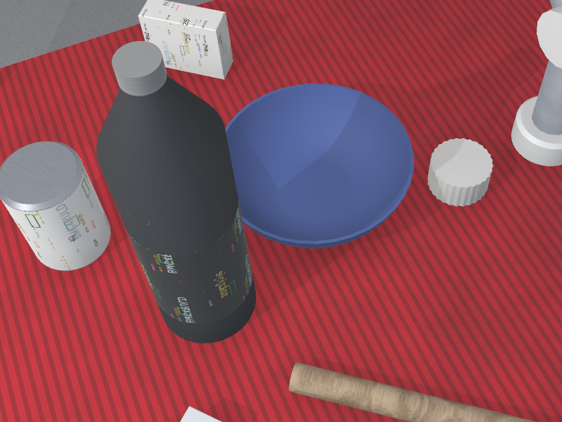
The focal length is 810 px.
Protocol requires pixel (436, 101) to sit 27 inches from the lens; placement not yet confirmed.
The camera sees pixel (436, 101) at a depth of 34 inches.
